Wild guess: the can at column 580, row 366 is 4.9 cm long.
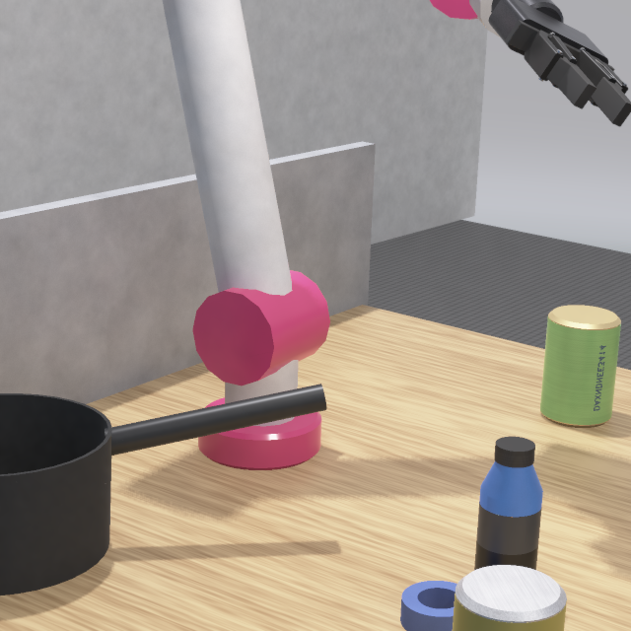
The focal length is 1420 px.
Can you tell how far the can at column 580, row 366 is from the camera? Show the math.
Real size: about 12.4 cm
Edge pixels: (575, 427), (585, 305)
Size in the image = sqrt((585 - 575)^2 + (427 - 305)^2) = 122 px
Distance = focal length * real size / size in the image = 1420 * 12.4 / 122 = 144.3 cm
